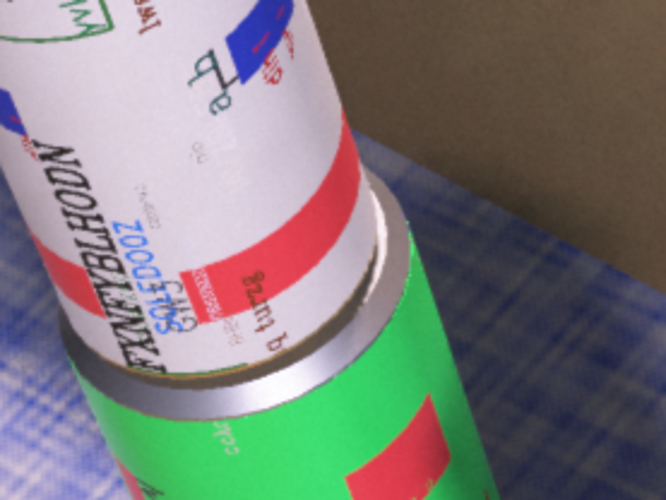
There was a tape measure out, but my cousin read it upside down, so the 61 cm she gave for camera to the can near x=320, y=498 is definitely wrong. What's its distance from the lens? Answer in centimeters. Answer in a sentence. The camera sees the can near x=320, y=498 at a depth of 76.4 centimetres.
